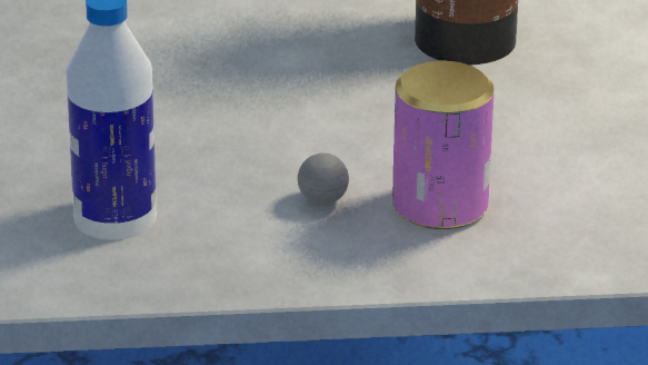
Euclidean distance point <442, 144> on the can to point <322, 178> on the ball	0.1 metres.
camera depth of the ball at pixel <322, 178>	1.84 metres.
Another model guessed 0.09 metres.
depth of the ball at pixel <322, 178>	1.84 metres.
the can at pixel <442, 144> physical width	0.07 metres.
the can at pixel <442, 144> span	0.13 metres.
